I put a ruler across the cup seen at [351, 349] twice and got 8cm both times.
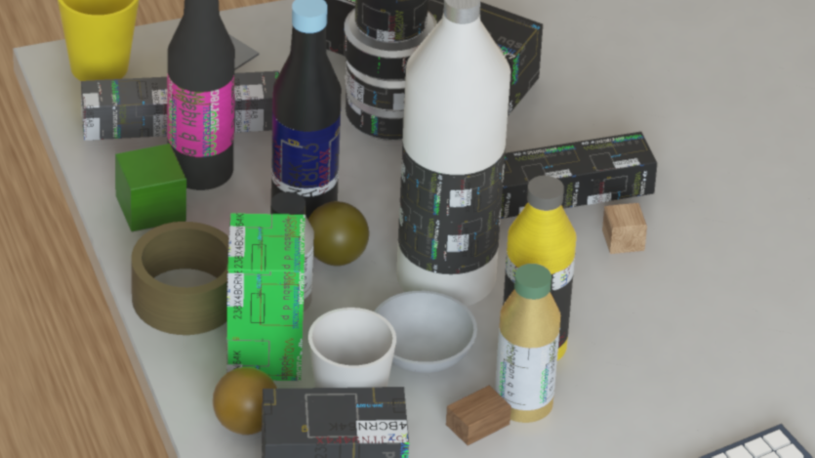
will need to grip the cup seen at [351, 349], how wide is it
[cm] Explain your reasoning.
True size ≈ 8.0 cm (from the question)
So the width is 8.0 cm.
